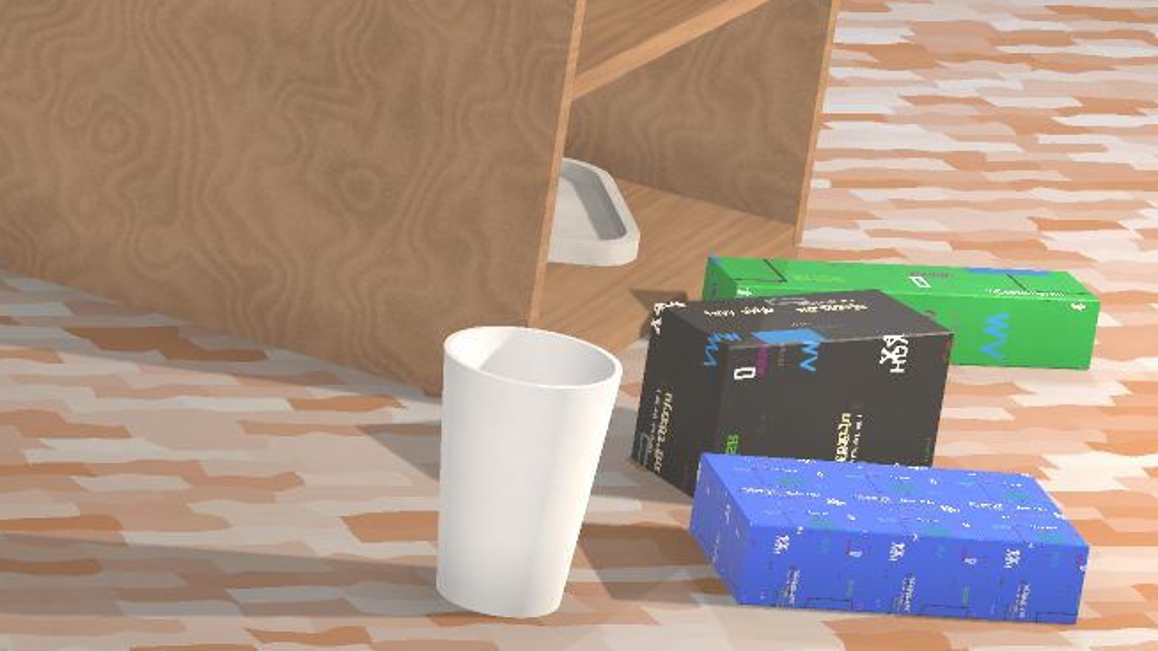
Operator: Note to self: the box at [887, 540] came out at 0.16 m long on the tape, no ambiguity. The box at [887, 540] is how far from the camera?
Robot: 2.63 m
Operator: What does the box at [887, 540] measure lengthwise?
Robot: 0.16 m
